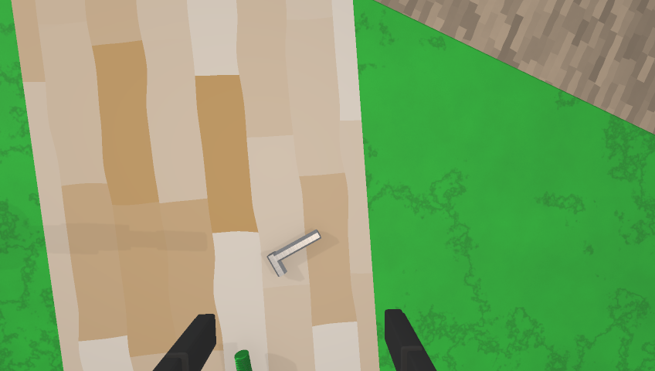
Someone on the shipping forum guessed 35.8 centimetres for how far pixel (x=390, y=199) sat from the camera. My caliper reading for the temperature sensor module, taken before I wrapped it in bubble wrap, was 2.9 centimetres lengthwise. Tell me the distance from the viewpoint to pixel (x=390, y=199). roughly 25 centimetres
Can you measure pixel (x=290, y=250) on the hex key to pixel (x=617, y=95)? roughly 141.2 centimetres
